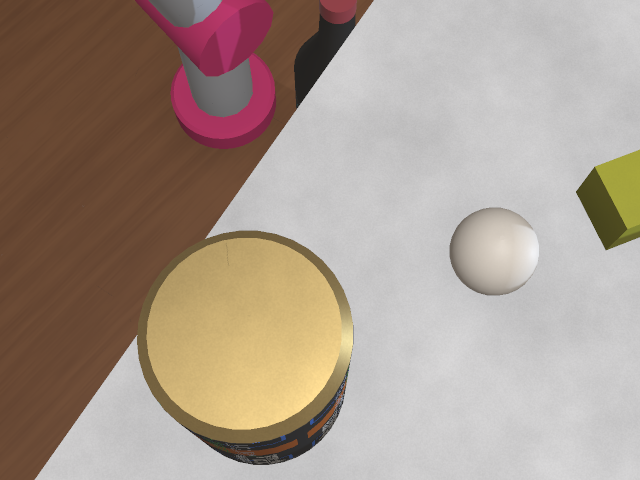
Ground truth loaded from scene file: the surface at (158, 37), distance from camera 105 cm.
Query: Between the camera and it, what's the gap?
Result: 105 cm
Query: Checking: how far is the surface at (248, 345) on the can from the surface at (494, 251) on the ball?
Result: 13.5 cm
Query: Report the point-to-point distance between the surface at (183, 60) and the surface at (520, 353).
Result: 57.7 cm
